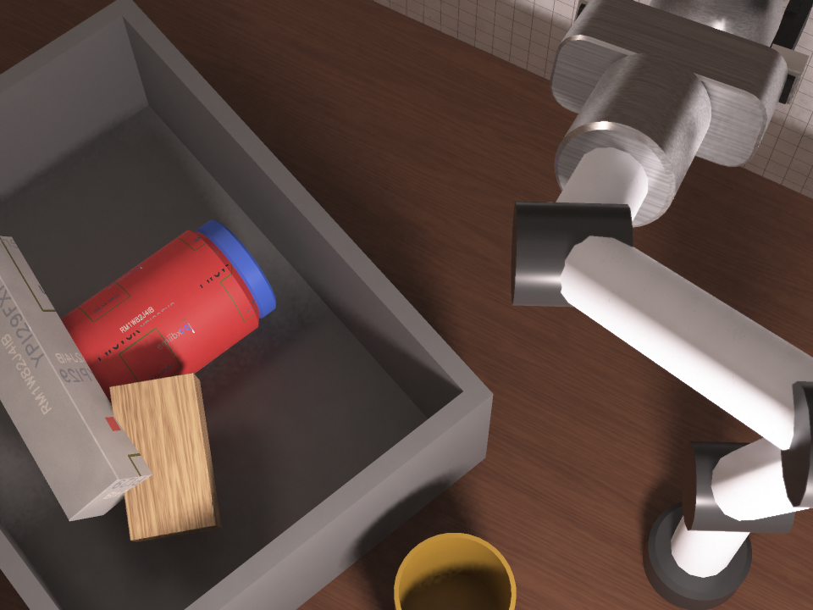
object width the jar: 0.08 meters.
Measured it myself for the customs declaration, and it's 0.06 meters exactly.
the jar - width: 0.06 meters.
